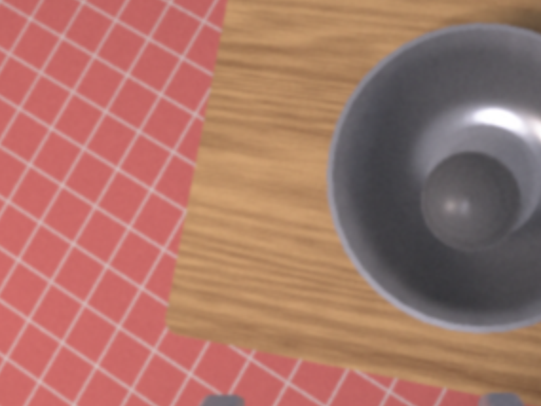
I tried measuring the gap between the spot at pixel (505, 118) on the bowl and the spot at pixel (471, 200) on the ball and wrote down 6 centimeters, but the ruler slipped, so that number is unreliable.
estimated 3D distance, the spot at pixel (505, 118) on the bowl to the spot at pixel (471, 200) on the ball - 7 centimeters
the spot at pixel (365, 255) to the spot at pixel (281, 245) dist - 7 centimeters
